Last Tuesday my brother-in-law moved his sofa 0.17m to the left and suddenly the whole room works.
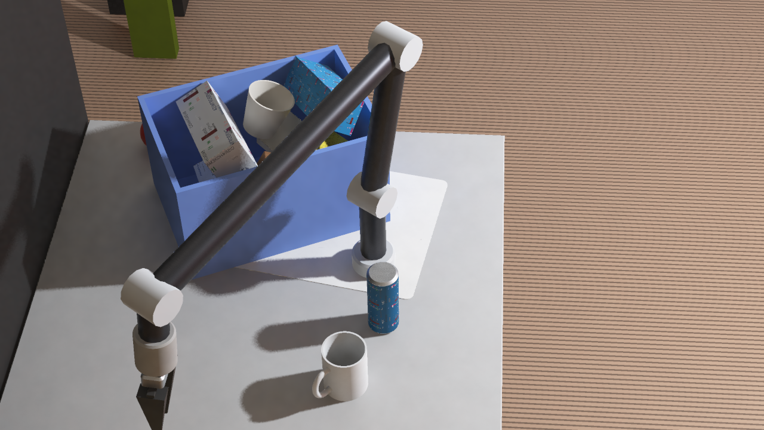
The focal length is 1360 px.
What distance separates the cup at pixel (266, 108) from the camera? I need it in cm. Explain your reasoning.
True size ≈ 10.5 cm
Edges: (247, 131), (279, 84)
Size in pixels = √((279 - 247)² + (131 - 84)²) = 57 px
Depth = focal length × true size / size in pixels = 1360 × 10.5 / 57 = 250.5 cm
